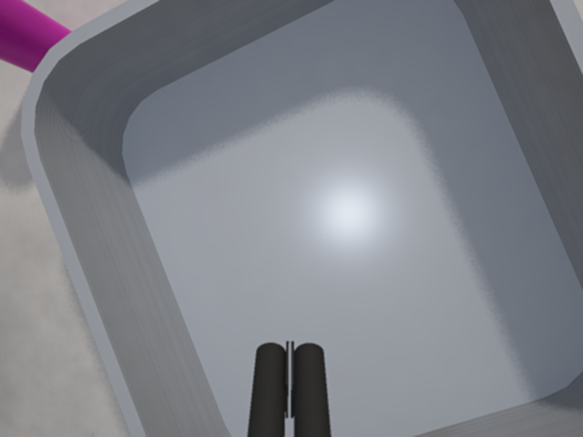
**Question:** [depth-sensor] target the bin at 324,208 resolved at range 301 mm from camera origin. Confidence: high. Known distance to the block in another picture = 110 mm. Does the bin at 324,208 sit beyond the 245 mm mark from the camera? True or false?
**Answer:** true

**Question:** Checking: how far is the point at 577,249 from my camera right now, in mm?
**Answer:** 258

